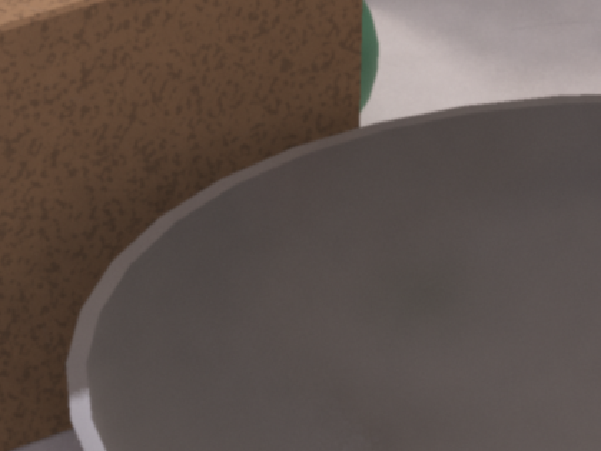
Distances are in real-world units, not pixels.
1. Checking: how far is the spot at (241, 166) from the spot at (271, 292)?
~2.9 centimetres
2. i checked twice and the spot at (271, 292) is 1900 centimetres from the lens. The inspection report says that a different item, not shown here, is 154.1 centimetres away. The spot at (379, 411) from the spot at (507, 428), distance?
They're about 2.2 centimetres apart.
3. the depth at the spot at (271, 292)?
Roughly 71.6 centimetres. The 1900 centimetres figure must have the wrong number or unit.
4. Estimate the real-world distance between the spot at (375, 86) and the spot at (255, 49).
I get 12.7 centimetres.
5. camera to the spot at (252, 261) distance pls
71.4 centimetres.
